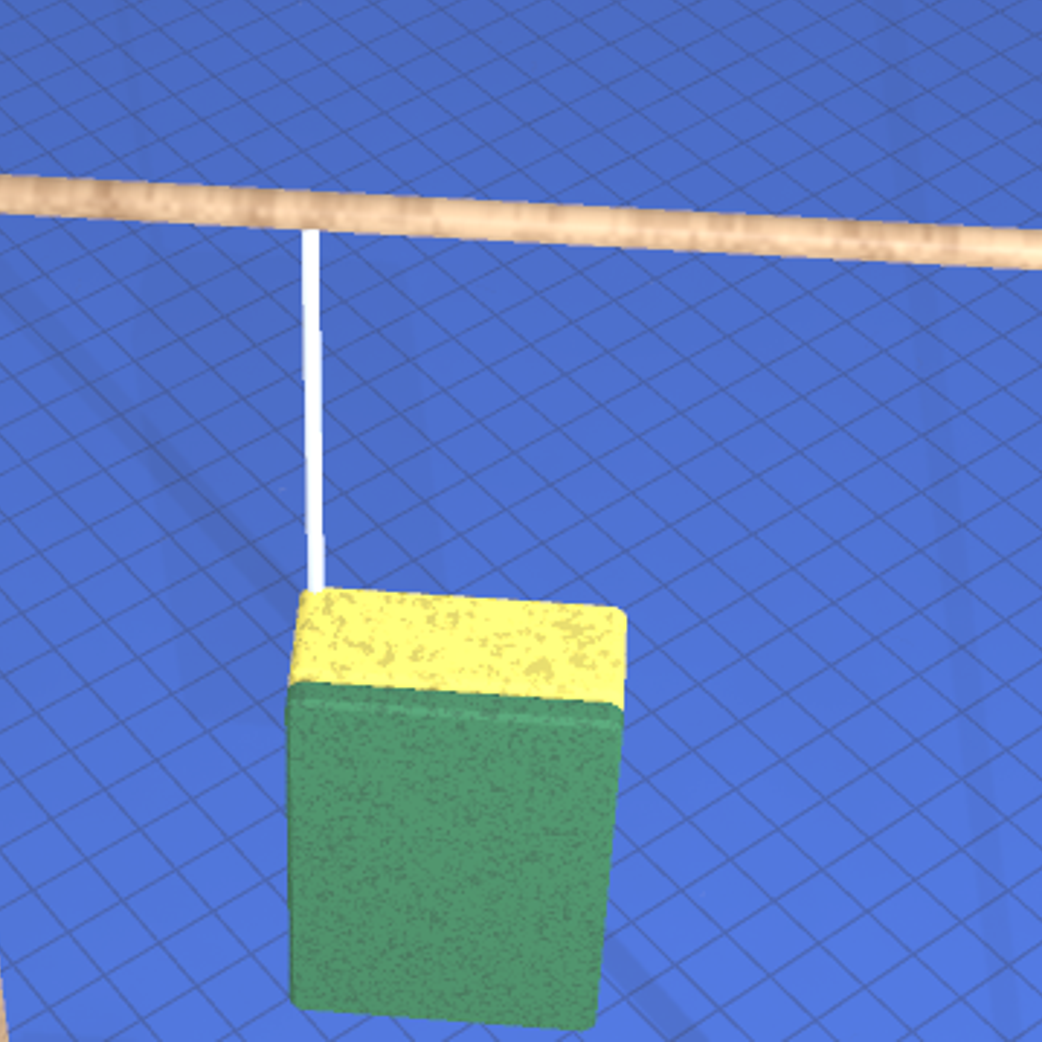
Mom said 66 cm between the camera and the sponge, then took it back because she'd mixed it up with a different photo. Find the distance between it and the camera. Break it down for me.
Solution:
Actual size ~ 5.7 cm
Edge pixels: (288, 798), (612, 819)
Apparent size = sqrt((612 - 288)**2 + (819 - 798)**2) = 325 px
Focal length ~ 3210 px
Distance = focal length * actual size / apparent size = 3210 * 5.7 / 325 = 56.3 cm
